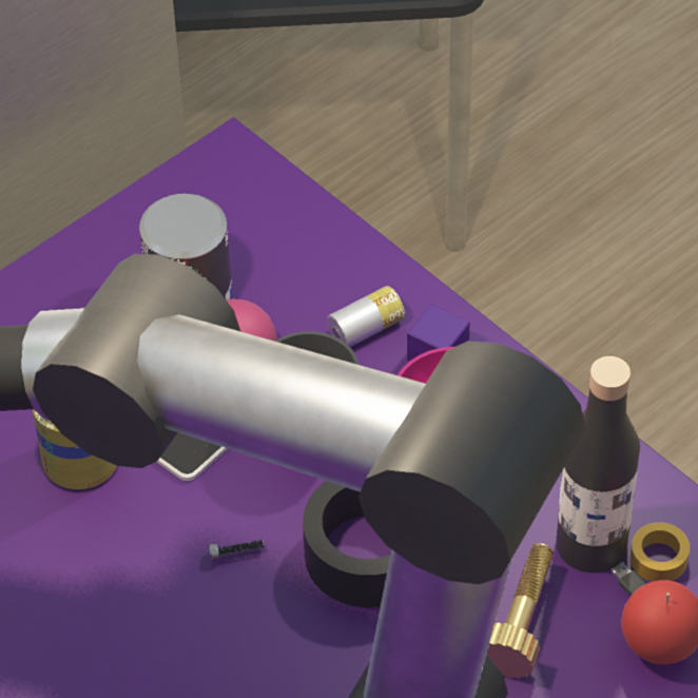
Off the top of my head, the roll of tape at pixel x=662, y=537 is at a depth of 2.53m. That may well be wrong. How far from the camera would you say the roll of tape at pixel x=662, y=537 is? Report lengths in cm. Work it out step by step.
Actual span ≈ 4.8 cm
Opposite edges: (631, 551), (689, 551)
Span in pixels = 689 - 631 = 58 px
Focal length ≈ 2530 px
Distance from the camera = focal length × actual span / span in pixels = 2530 × 4.8 / 58 = 209.4 cm
